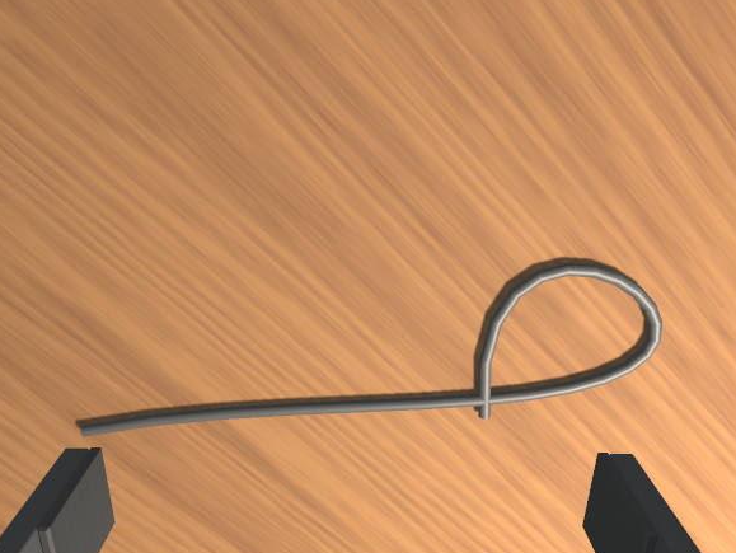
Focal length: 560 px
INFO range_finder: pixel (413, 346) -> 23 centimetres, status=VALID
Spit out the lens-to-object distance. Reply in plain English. The range from the camera to pixel (413, 346) is 23 centimetres.
